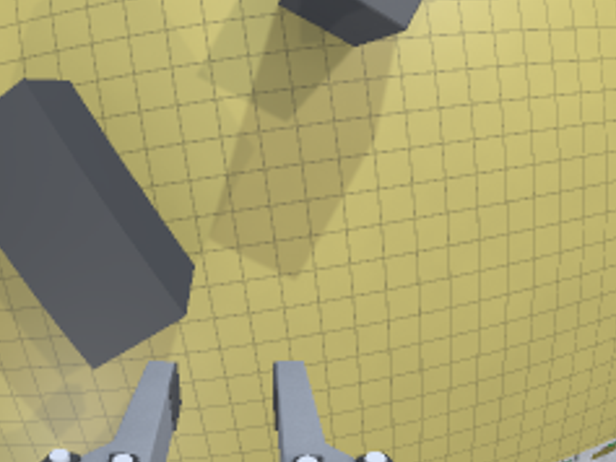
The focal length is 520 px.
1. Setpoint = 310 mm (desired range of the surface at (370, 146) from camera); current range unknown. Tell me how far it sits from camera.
263 mm
